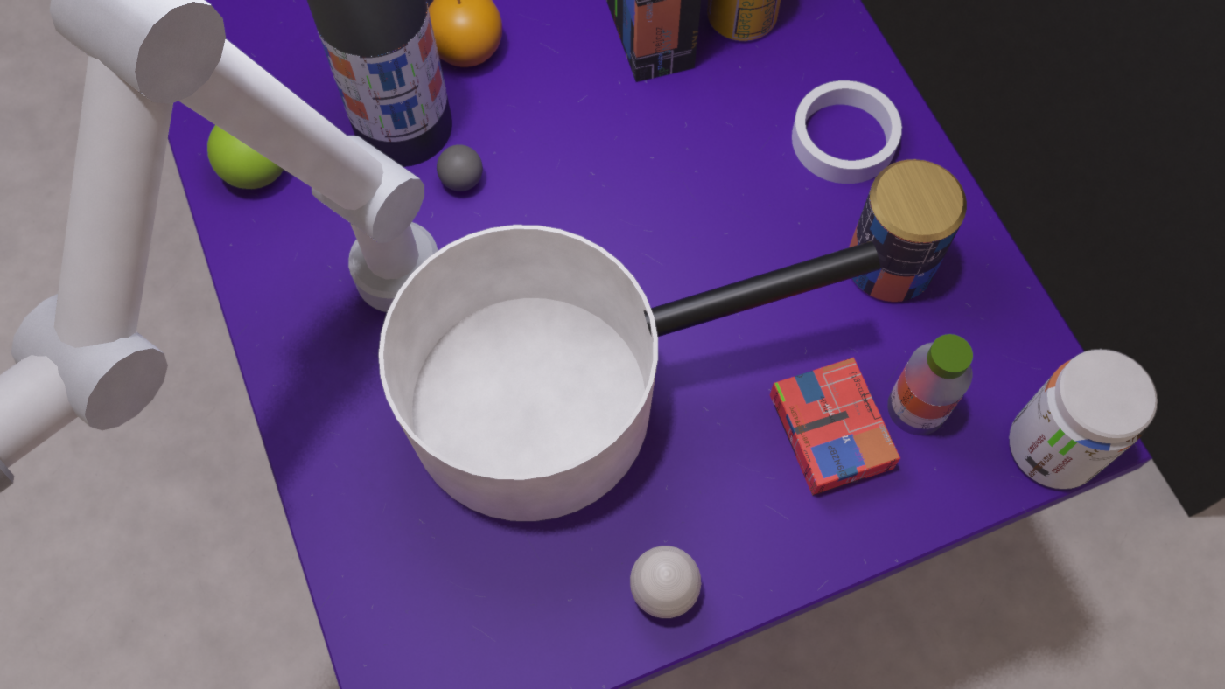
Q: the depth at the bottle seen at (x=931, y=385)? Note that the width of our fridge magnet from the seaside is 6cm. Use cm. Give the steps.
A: Real size ~ 4.6 cm
Edges: (906, 365), (958, 401)
Apparent size = sqrt((958 - 906)**2 + (401 - 365)**2) = 63 px
Focal length ~ 1180 px
Depth = focal length * real size / apparent size = 1180 * 4.6 / 63 = 86.2 cm
